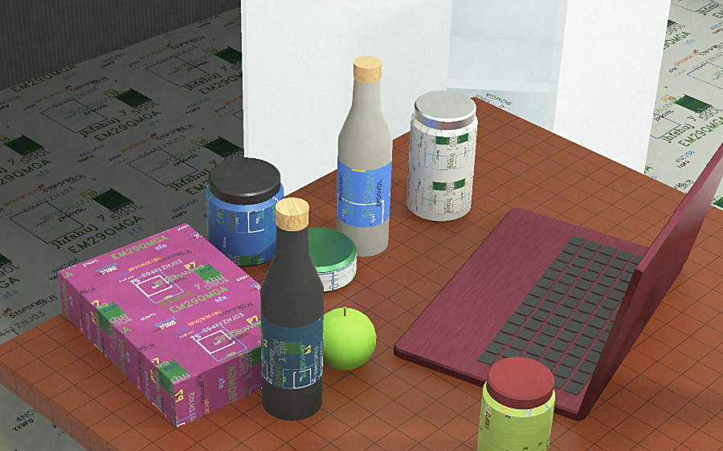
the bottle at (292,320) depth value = 1.43 m
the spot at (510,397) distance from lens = 1.37 m
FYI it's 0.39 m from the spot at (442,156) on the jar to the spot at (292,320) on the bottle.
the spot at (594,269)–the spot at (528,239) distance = 0.09 m
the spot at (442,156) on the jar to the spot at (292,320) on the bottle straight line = 0.39 m
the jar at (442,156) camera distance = 1.76 m
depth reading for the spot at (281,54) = 2.5 m
